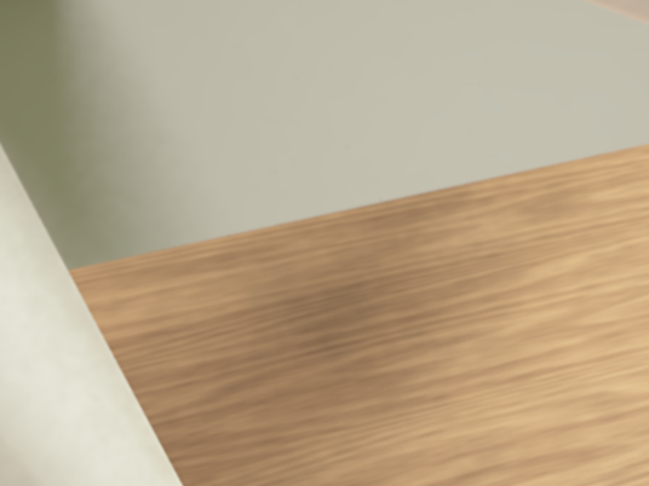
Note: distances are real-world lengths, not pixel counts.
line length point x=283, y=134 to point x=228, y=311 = 116 centimetres.
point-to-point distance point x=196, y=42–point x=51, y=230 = 53 centimetres.
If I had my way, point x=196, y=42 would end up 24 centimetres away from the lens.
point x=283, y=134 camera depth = 171 centimetres.
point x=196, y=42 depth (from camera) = 190 centimetres.
